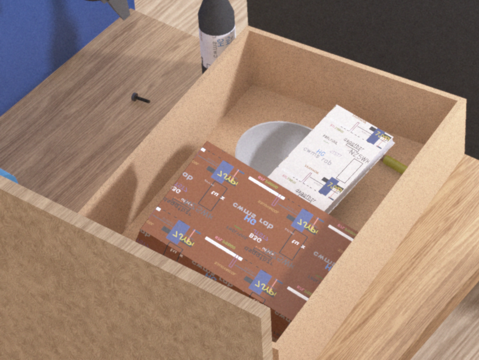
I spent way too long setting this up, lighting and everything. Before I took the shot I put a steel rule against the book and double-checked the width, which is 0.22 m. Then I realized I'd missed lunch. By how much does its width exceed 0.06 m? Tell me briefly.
That comes to 0.16 m.
